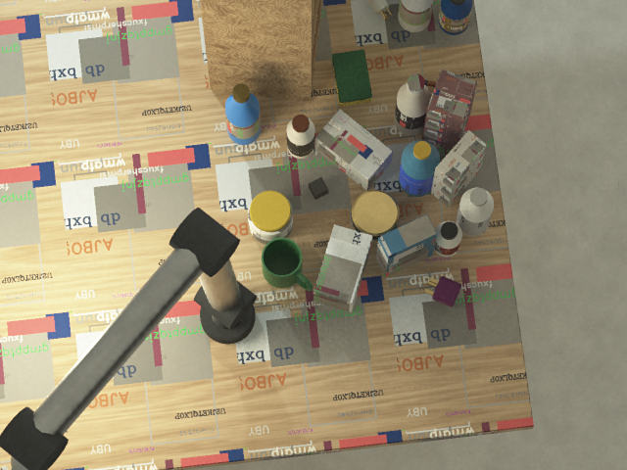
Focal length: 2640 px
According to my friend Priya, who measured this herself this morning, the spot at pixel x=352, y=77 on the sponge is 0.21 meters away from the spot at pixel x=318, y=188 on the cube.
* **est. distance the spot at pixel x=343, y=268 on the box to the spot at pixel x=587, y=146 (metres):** 1.04
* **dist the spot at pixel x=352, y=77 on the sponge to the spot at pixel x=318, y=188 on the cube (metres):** 0.21
